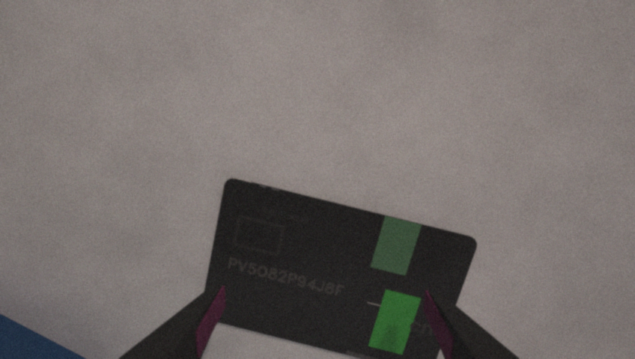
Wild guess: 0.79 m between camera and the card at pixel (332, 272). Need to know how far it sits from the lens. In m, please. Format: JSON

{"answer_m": 0.12}

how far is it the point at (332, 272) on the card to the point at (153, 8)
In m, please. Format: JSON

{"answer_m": 0.102}

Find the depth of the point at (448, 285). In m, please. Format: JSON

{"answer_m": 0.118}

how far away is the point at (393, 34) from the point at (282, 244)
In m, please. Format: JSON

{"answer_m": 0.076}

